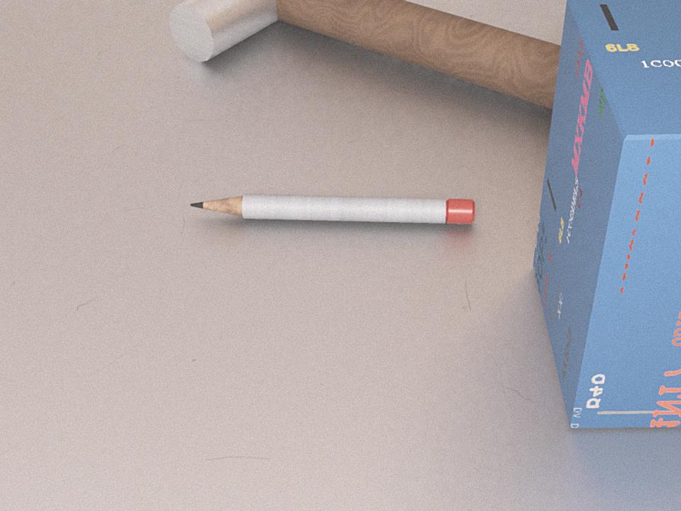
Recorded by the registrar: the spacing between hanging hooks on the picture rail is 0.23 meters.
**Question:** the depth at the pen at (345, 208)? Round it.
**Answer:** Roughly 0.33 meters

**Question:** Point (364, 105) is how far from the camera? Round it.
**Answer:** Roughly 0.4 meters

